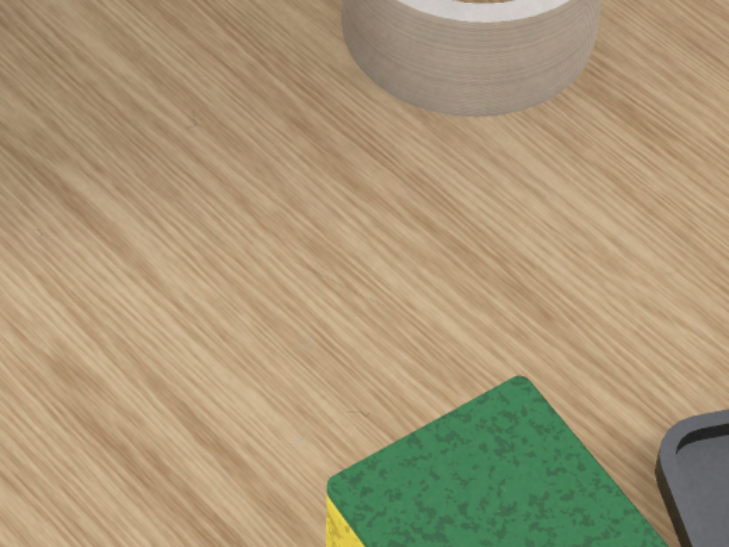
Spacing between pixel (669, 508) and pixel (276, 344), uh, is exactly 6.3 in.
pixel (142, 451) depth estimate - 29.5 in.
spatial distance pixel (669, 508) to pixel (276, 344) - 6.3 in.
